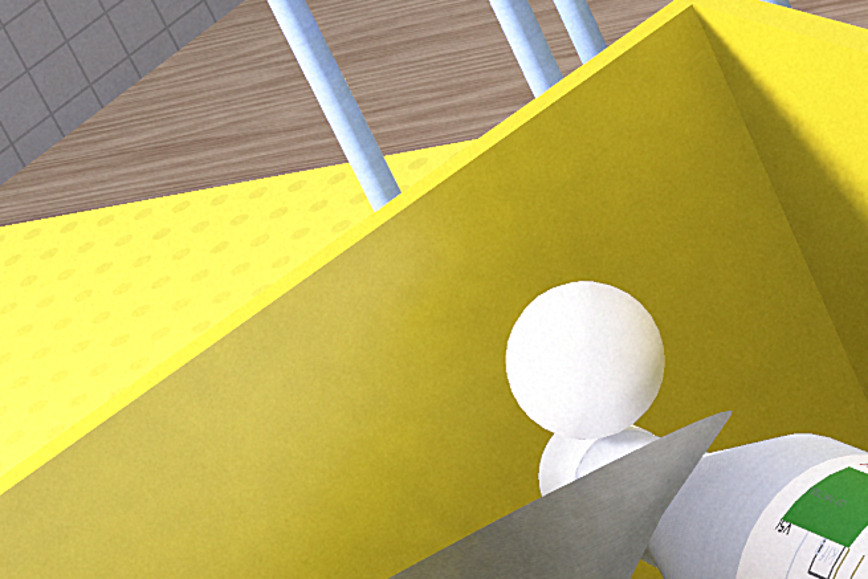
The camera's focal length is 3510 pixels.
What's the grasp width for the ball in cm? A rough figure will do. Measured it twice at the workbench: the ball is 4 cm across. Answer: 4 cm, as you mentioned.
